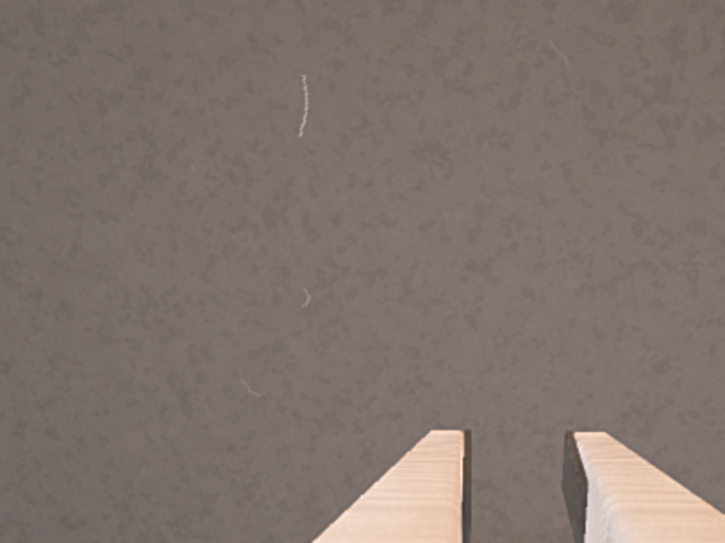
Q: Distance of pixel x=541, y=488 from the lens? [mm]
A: approximately 311mm
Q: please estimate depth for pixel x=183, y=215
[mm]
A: approximately 309mm
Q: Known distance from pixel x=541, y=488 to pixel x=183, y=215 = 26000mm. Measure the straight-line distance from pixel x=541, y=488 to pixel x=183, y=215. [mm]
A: About 201mm, going by the photo. Is 26000mm a typo?
